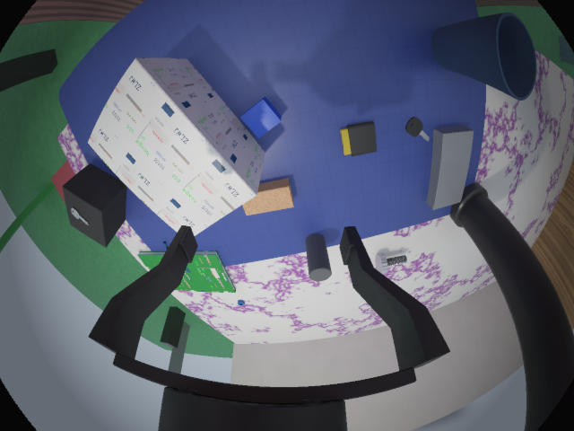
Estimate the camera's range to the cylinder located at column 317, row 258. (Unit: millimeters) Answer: 273
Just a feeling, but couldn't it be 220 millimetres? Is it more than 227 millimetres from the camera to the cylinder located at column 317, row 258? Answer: yes
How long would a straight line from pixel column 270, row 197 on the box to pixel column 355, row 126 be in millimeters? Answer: 129
